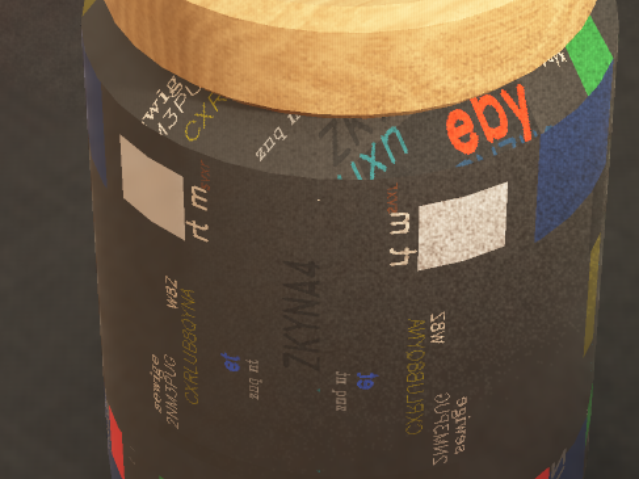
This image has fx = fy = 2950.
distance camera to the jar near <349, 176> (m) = 0.324
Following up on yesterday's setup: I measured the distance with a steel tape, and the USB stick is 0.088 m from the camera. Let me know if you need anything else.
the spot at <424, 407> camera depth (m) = 0.347
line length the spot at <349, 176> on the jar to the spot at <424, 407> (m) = 0.036
